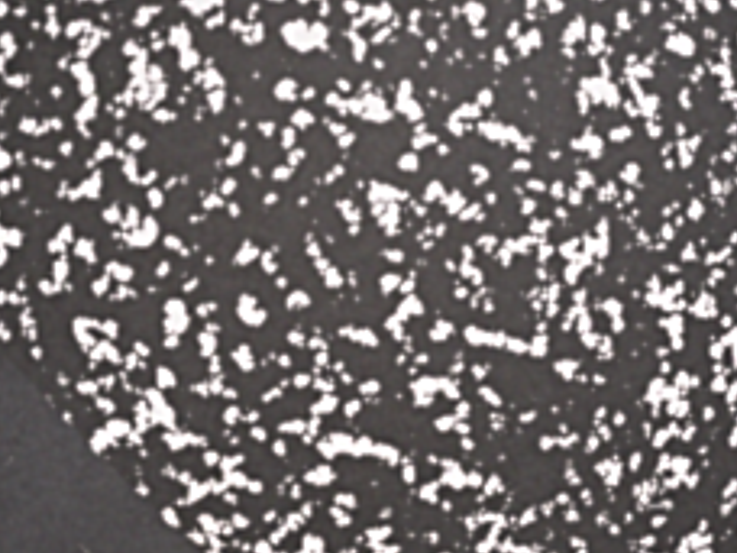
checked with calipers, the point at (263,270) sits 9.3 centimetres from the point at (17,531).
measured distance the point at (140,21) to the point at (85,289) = 6 centimetres
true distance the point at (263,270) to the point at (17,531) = 9.3 centimetres
